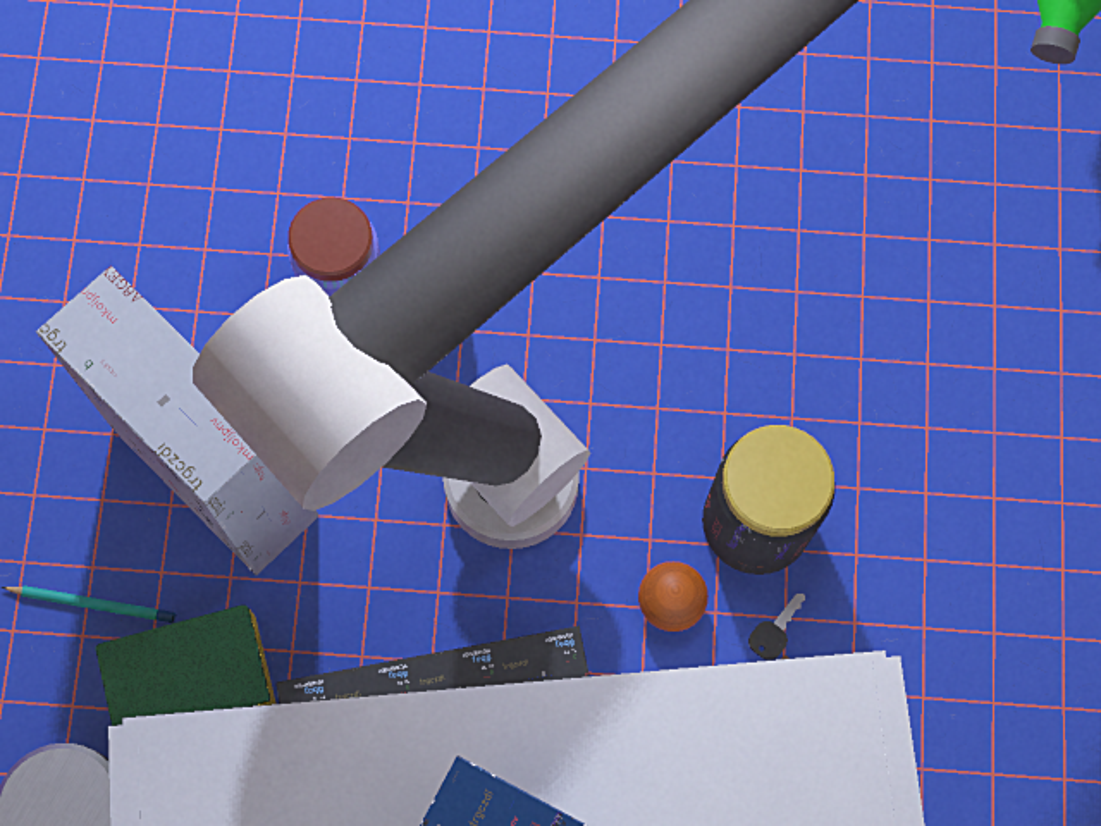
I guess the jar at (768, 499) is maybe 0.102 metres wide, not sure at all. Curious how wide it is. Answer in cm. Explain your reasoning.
Depth ≈ 117.1 cm
Edge pixels: (716, 473), (819, 525)
Apparent size = √((819 − 716)² + (525 − 473)²) = 115 px
Focal length ≈ 1840 px
Actual size = depth × apparent size / focal length = 117.1 × 115 / 1840 = 7.3 cm
